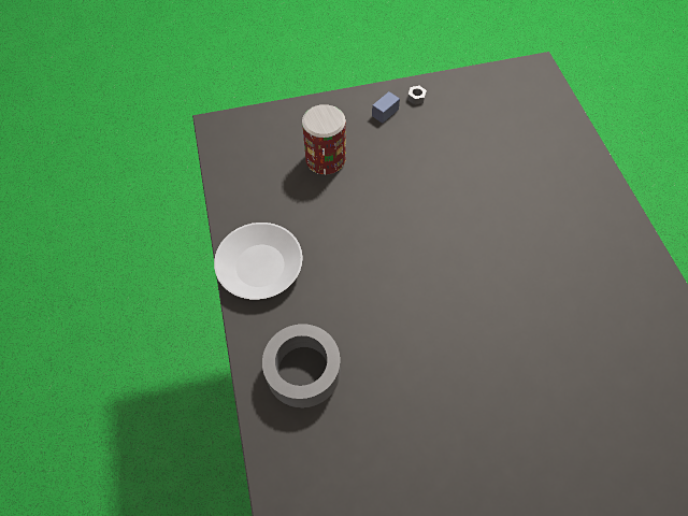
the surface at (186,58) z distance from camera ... 234 cm.
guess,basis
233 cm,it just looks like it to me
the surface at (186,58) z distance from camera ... 234 cm.
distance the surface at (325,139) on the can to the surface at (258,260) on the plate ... 23 cm.
